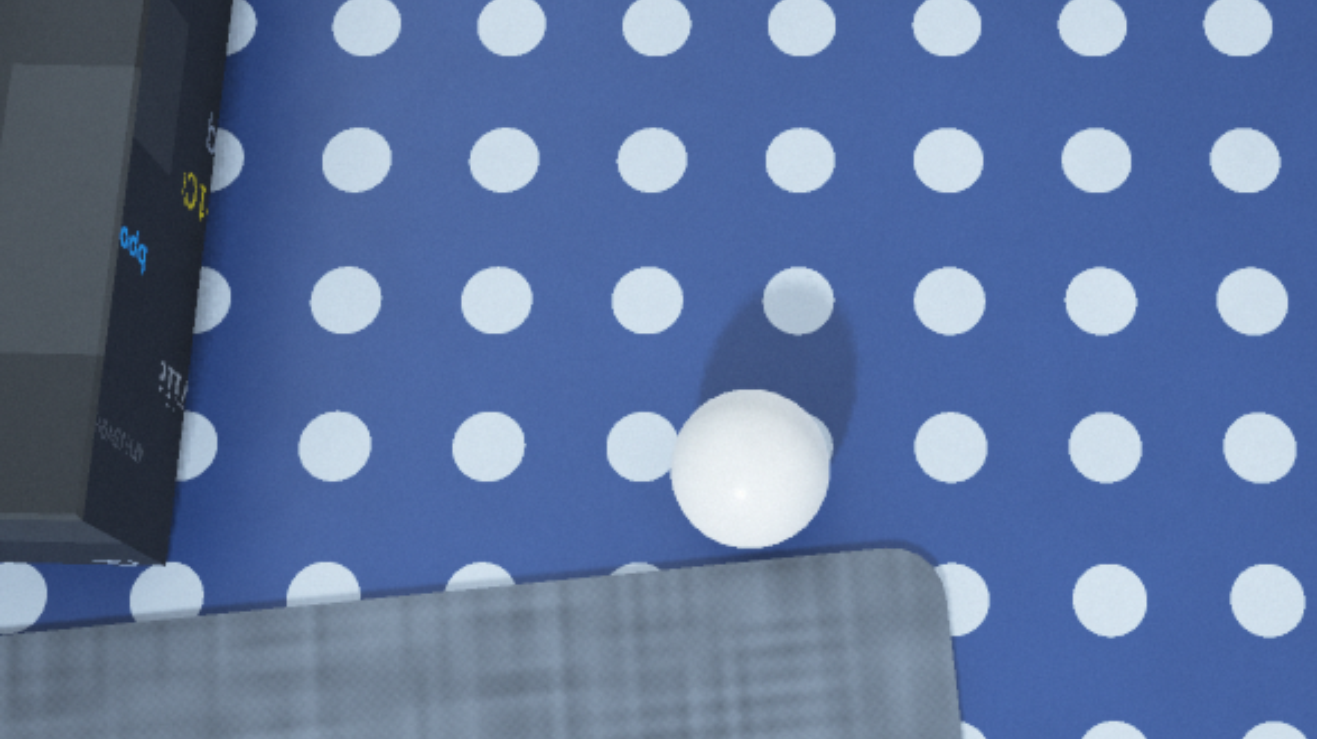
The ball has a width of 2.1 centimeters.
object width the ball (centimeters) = 2.1
